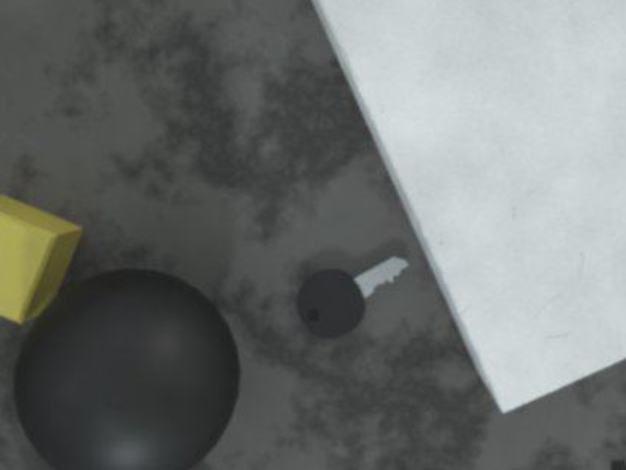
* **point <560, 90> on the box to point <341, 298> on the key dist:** 0.103 m.
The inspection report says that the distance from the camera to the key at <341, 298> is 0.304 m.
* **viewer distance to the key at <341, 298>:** 0.304 m.
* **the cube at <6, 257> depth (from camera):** 0.28 m.
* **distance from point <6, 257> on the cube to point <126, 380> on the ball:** 0.065 m.
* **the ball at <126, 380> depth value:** 0.245 m.
